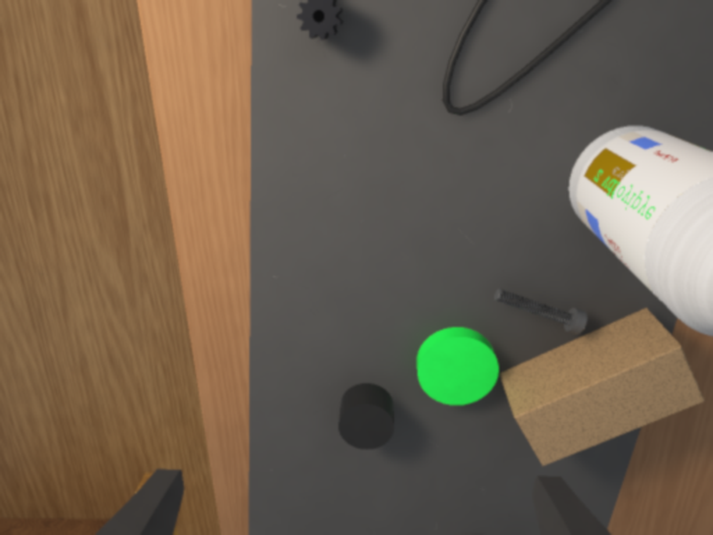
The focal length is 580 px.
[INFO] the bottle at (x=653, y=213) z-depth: 23.8 centimetres
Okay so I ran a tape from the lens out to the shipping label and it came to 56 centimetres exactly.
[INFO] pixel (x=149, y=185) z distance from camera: 119.6 centimetres
